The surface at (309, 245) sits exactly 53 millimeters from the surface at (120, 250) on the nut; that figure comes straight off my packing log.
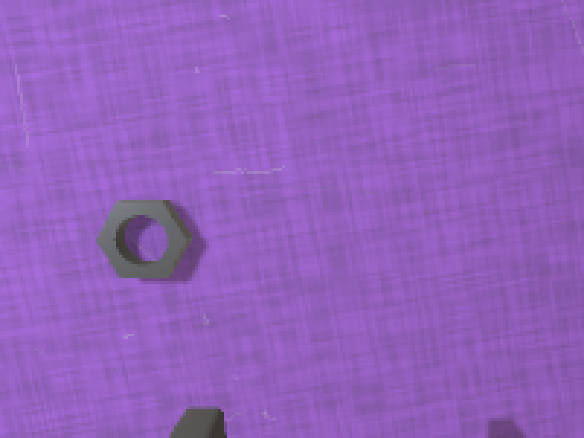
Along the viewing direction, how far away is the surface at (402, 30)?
256 millimeters
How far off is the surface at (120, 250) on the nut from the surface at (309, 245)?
53 millimeters
